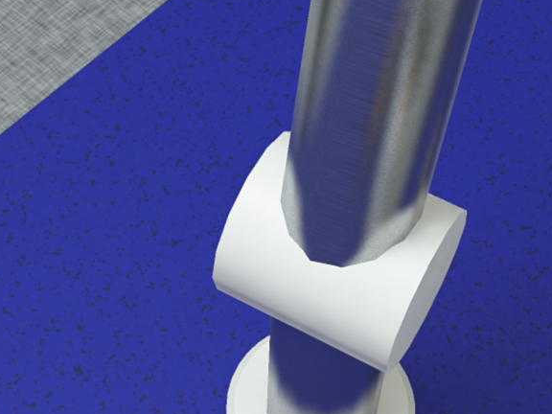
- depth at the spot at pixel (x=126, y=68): 35.1 in
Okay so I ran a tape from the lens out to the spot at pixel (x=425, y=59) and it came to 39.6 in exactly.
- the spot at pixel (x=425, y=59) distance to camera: 39.6 in
